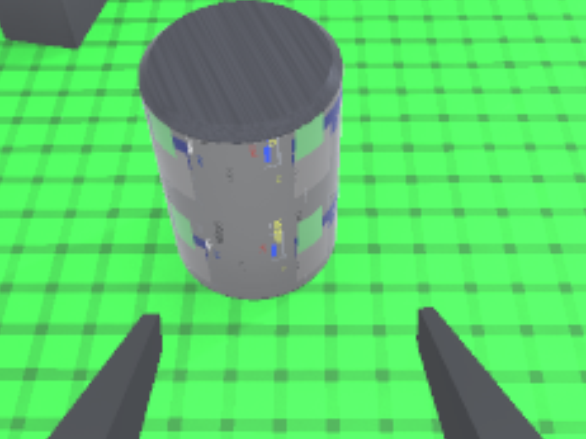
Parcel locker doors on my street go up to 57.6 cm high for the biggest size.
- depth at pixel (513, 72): 41.9 cm
